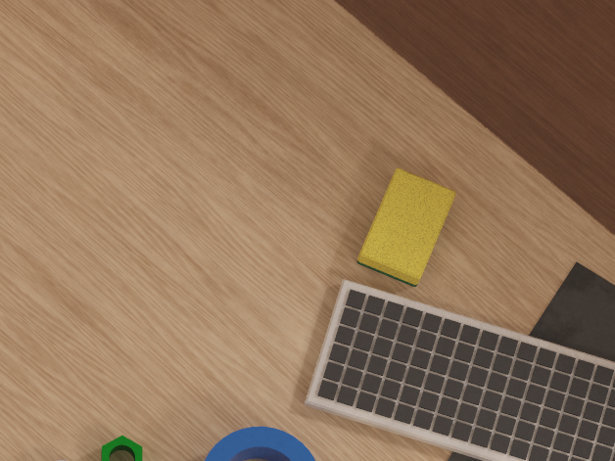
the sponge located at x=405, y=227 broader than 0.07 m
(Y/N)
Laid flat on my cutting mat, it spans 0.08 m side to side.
Y.
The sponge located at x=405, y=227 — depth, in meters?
3.46 m.
